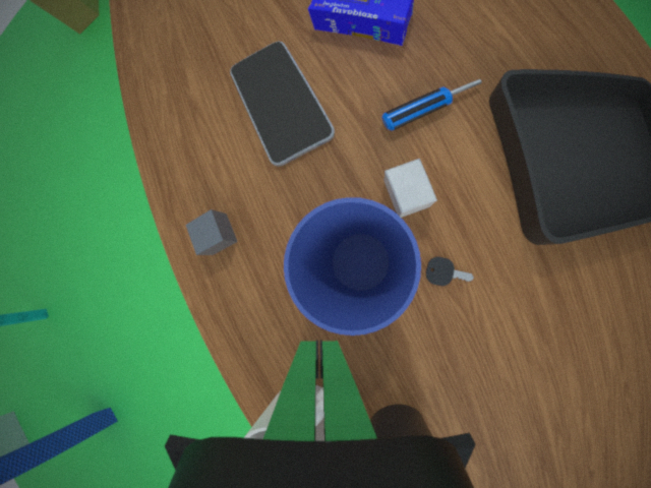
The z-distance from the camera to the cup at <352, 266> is 29.5 cm.
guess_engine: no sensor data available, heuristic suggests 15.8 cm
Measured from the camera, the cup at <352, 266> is 29.5 cm away.
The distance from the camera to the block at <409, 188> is 25.2 cm.
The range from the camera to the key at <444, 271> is 28.1 cm.
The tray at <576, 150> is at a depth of 25.7 cm.
